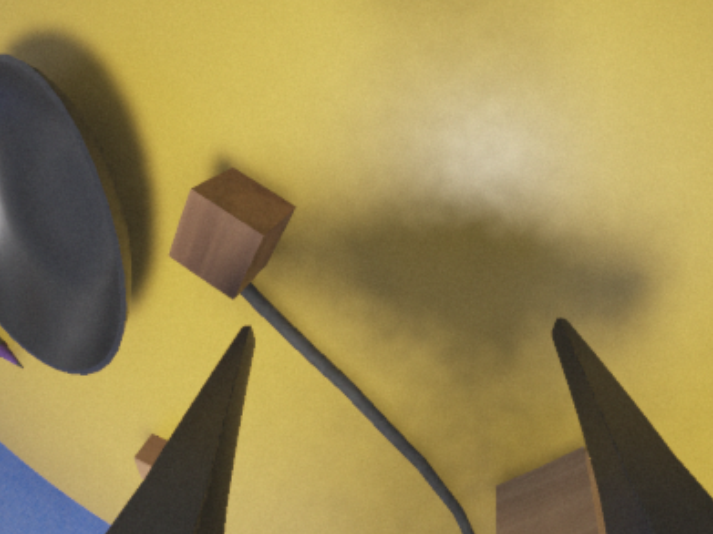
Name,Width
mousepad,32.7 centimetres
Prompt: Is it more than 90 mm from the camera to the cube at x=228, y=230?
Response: yes

